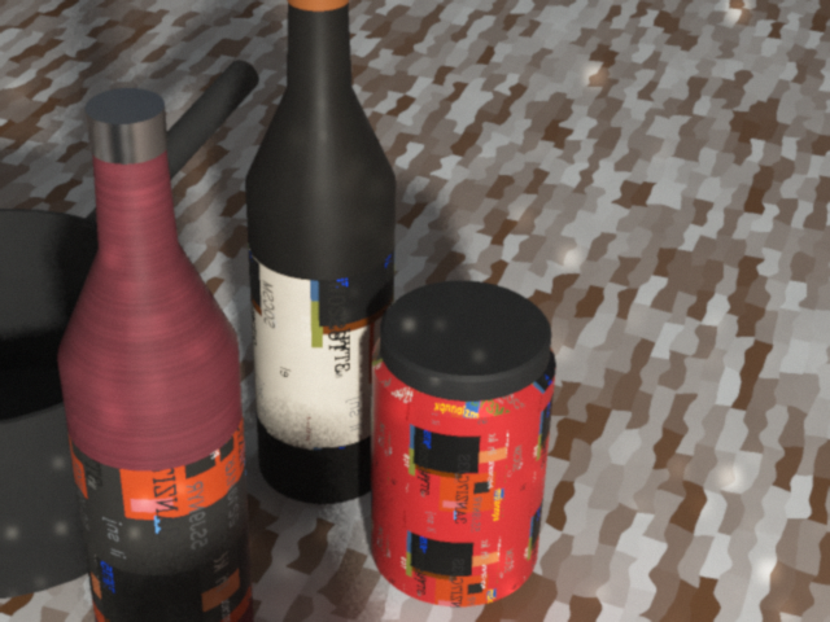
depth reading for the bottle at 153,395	60.7 centimeters
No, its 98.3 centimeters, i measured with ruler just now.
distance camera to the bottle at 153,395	98.3 centimeters
